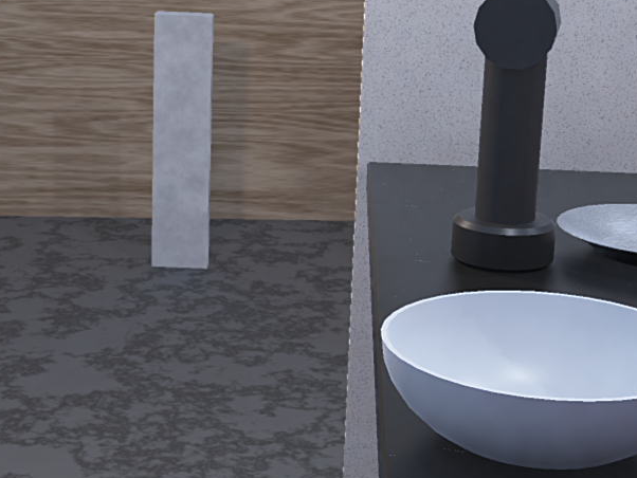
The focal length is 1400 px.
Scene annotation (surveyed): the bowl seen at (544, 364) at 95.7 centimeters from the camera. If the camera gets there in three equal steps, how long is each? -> 31.9 centimeters.
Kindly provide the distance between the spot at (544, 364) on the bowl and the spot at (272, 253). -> 324.5 centimeters.
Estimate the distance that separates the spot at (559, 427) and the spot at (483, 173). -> 50.4 centimeters.
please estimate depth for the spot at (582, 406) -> 77.4 centimeters.
